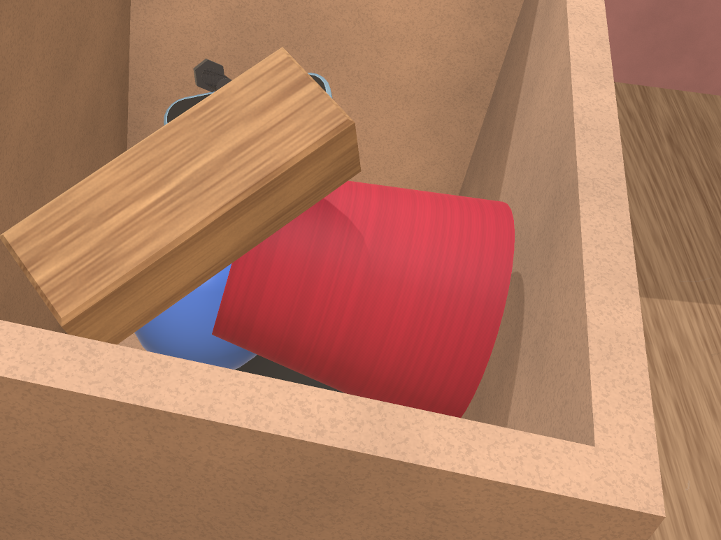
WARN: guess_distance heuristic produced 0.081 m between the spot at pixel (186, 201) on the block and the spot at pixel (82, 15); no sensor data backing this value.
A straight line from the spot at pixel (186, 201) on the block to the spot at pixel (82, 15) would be 0.154 m long.
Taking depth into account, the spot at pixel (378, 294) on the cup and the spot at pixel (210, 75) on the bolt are 0.165 m apart.
